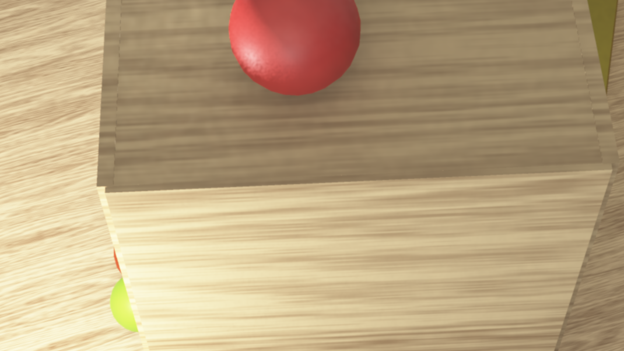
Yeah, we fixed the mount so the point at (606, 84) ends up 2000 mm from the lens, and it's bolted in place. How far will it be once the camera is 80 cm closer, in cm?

120 cm

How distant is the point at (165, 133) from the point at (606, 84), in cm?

126.2 cm

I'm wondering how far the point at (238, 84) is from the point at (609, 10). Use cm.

131.1 cm

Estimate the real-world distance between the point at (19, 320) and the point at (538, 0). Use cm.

111 cm

